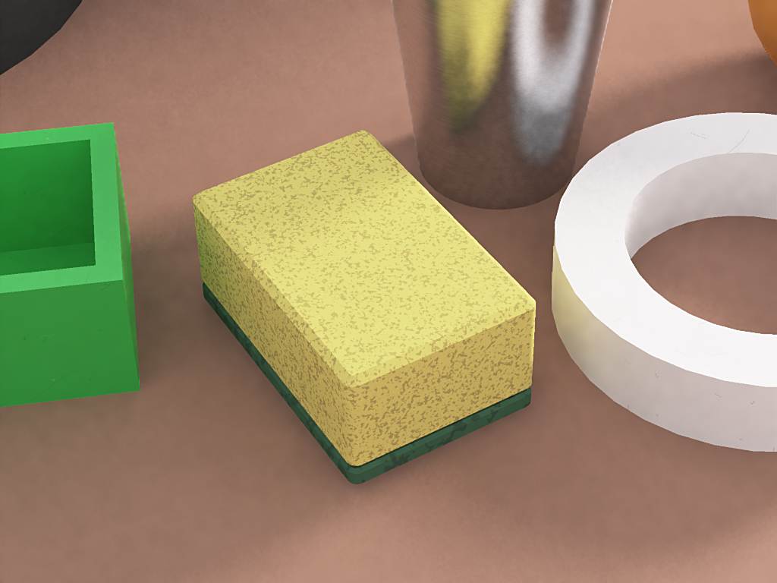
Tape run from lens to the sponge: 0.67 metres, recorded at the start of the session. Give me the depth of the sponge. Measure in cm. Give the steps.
Distance from the camera = 67.0 cm (from the question)
There's nothing to calculate: the depth is 67.0 cm.
